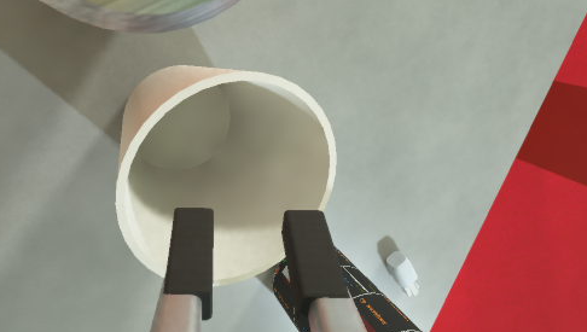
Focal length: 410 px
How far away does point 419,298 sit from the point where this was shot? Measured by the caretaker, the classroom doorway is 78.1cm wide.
Approximately 38.1cm.
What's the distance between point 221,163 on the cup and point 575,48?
206.2cm
